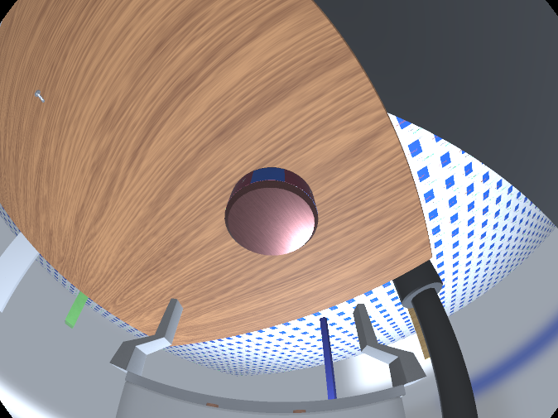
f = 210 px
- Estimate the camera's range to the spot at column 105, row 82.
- approximately 132 mm
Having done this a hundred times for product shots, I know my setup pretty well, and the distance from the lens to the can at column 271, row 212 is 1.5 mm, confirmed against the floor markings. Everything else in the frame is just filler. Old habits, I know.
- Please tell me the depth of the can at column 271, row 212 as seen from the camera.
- It looks closer to 177 mm, so I'd double-check that 1.5 mm.
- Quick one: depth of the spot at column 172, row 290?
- approximately 317 mm
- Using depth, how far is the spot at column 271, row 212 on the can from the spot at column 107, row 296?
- approximately 510 mm
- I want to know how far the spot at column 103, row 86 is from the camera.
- approximately 134 mm
